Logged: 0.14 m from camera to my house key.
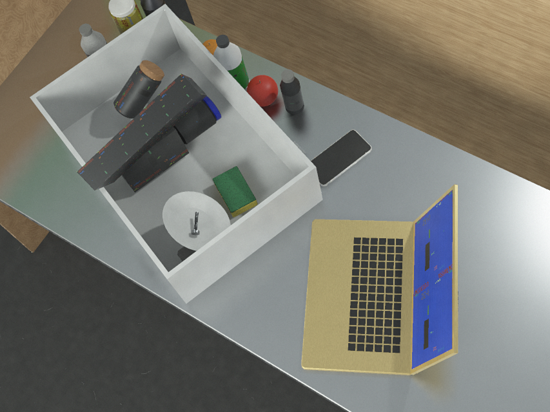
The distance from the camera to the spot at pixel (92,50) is 2.07 m.
